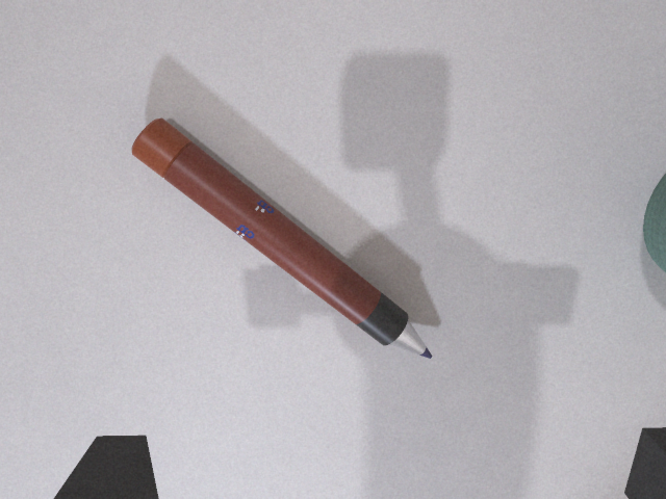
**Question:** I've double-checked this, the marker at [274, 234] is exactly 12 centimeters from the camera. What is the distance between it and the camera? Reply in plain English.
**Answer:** It's 12 centimeters away.

